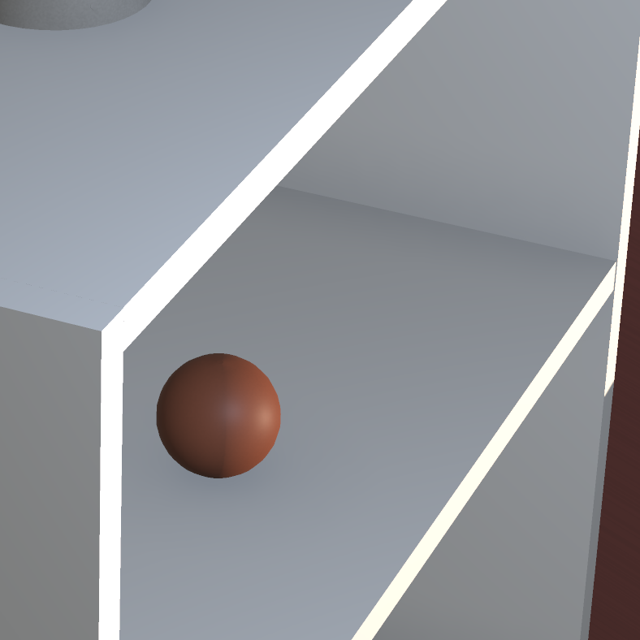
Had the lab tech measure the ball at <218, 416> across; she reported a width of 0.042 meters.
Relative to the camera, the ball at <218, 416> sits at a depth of 1.111 meters.
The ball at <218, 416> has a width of 0.042 meters.
